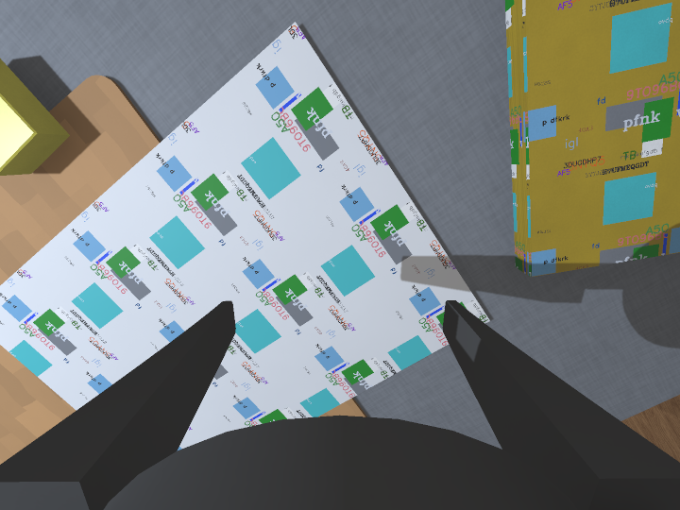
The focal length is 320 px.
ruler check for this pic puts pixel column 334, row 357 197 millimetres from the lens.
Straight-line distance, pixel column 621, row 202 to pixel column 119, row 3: 253 millimetres.
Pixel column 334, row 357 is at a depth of 197 millimetres.
